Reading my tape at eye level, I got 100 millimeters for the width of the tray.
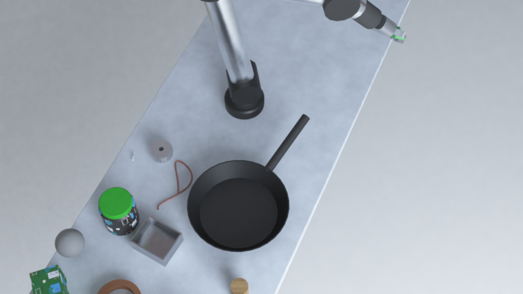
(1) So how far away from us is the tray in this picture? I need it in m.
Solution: The camera sees the tray at a depth of 1.61 meters.
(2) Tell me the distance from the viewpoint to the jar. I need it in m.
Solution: The camera sees the jar at a depth of 1.54 meters.
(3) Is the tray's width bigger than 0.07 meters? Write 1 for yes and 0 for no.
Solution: 1
